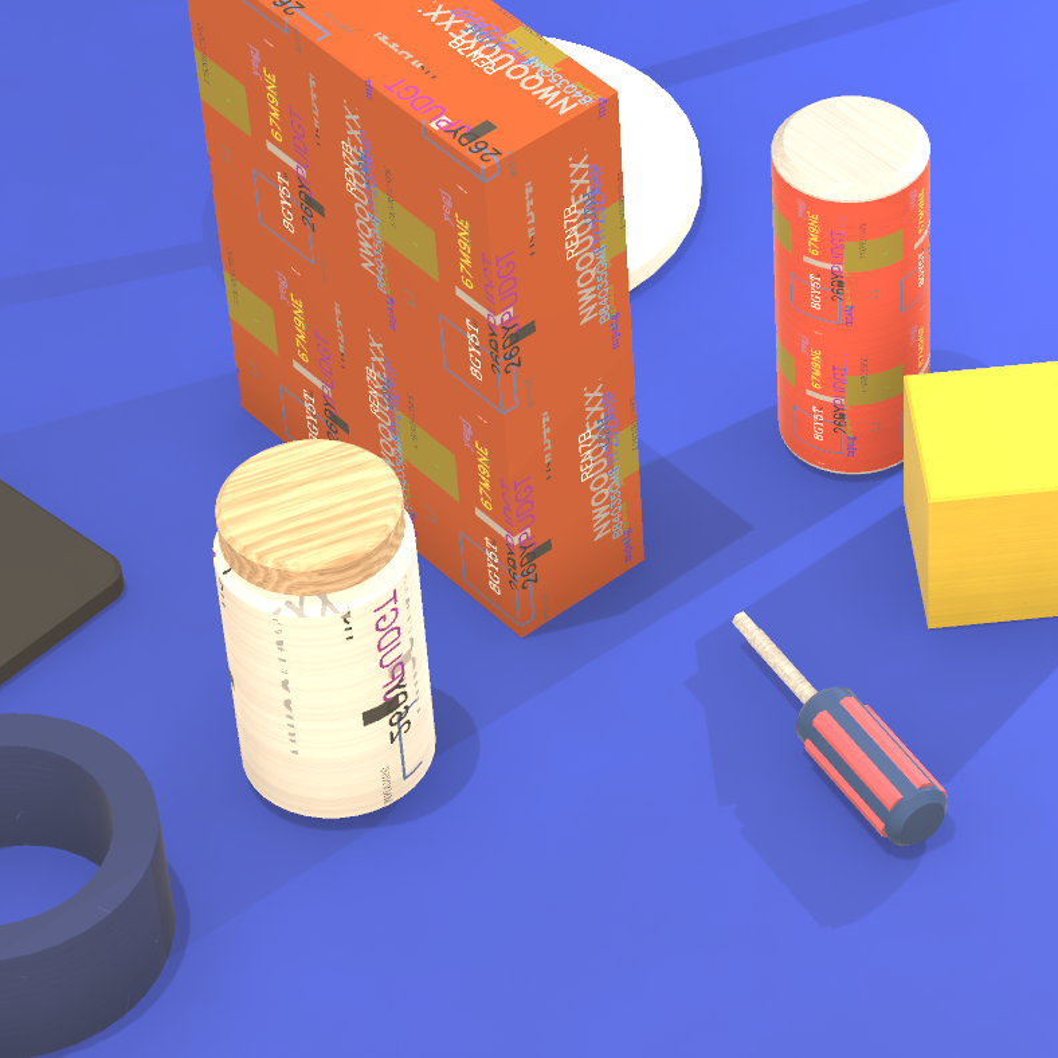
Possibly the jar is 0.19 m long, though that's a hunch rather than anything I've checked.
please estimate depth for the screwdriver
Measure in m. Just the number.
1.6

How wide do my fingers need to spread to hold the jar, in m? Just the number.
0.06

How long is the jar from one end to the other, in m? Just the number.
0.13

